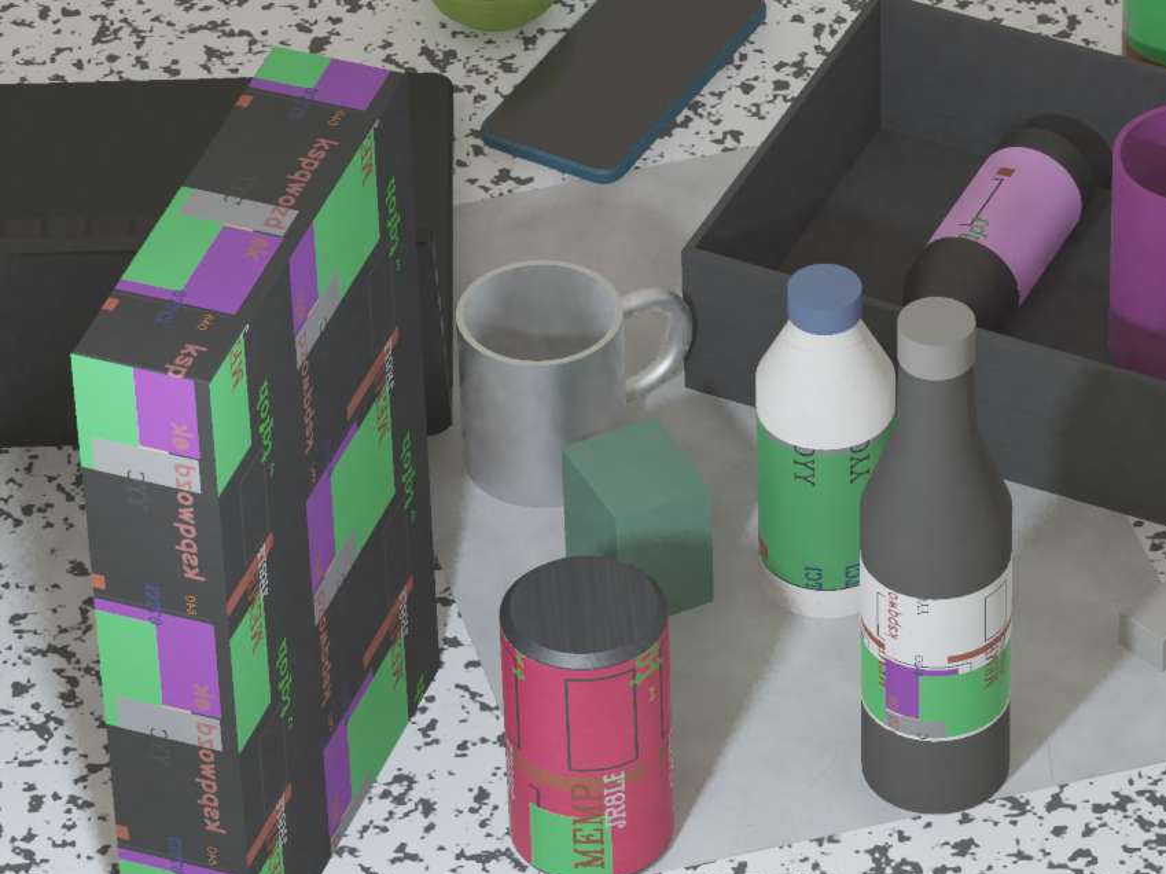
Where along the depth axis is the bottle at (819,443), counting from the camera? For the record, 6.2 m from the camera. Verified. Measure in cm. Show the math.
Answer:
Depth = 620.0 cm (given)
So the depth is 620.0 cm.
